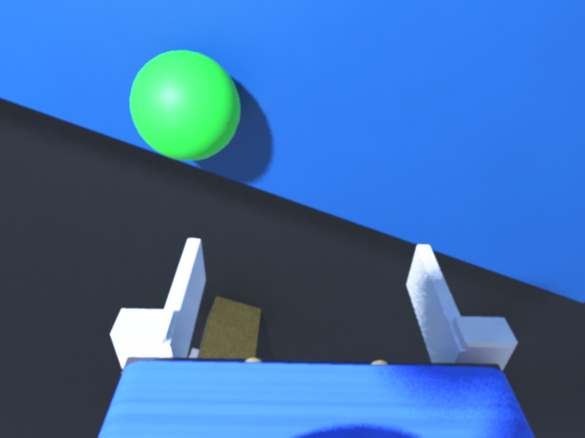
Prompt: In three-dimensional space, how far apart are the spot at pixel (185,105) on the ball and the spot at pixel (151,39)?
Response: 8.2 centimetres

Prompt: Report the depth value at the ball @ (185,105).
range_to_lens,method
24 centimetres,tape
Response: 24 centimetres

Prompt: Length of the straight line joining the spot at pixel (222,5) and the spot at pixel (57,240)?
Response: 150.3 centimetres

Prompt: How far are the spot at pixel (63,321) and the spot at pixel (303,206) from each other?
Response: 120.1 centimetres

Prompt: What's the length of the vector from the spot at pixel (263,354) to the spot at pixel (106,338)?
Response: 70.5 centimetres

